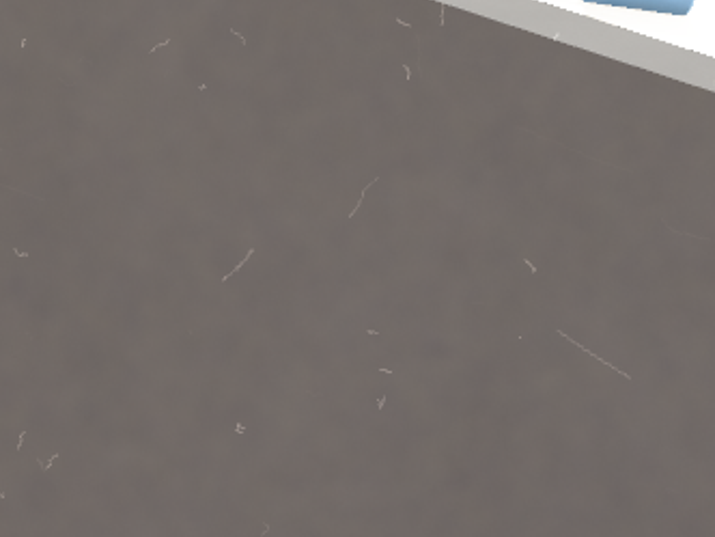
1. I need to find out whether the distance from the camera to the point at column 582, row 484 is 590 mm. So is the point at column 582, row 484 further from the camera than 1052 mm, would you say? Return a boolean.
false
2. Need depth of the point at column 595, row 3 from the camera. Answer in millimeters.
It's about 1390 mm away.
